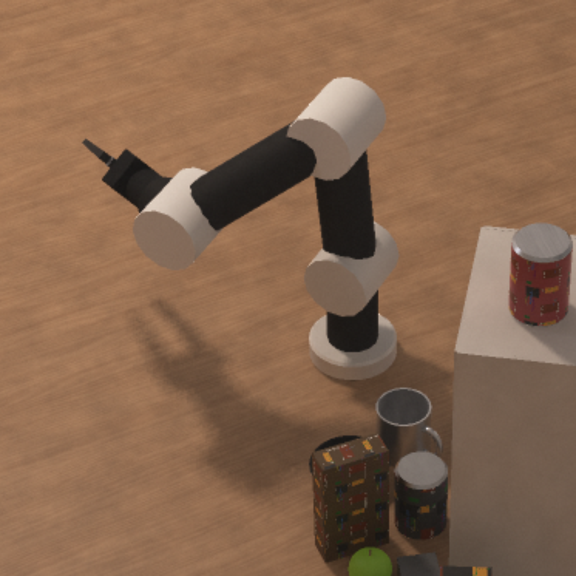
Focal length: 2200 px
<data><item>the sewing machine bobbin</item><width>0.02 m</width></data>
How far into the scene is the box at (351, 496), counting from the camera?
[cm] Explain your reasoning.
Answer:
Actual size ≈ 10.5 cm
Opposite edges: (314, 499), (389, 496)
Apparent size = √((389 − 314)² + (499 − 496)²) = 75 px
Distance from the camera = focal length × actual size ÷ apparent size = 2200 × 10.5 ÷ 75 = 308.0 cm
